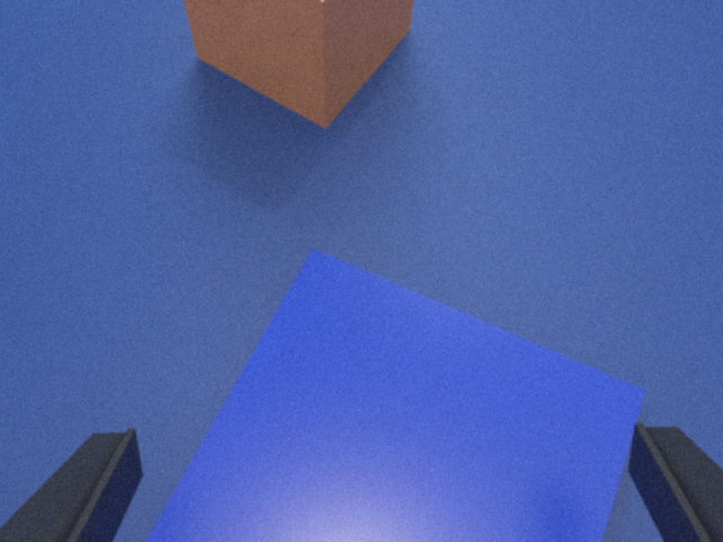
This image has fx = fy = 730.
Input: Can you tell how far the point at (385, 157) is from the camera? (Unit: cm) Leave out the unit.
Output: 19.9
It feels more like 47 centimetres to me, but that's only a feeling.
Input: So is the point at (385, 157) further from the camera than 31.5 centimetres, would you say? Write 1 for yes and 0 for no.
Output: 0
